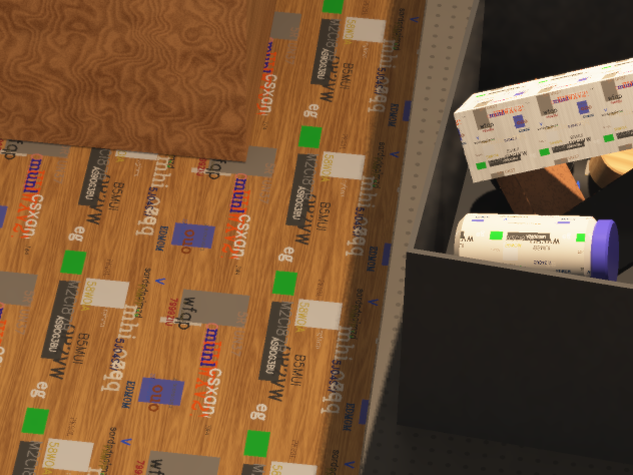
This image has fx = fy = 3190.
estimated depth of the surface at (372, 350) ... 12.9 feet
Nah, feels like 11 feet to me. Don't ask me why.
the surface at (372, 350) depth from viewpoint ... 12.9 feet
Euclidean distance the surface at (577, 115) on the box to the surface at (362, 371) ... 3.9 feet
